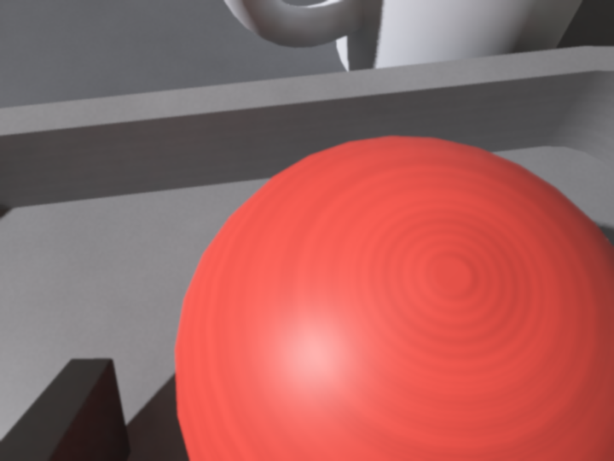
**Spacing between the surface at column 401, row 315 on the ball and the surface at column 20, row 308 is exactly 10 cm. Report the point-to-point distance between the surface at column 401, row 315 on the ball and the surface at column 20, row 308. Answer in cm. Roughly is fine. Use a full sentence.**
The vector from the surface at column 401, row 315 on the ball to the surface at column 20, row 308 has a length of 10 cm.

